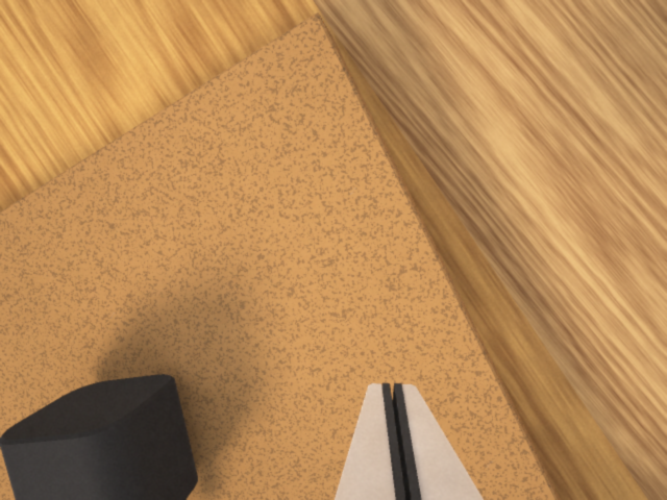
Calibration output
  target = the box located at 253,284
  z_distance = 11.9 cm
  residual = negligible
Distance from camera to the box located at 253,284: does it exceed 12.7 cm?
nope
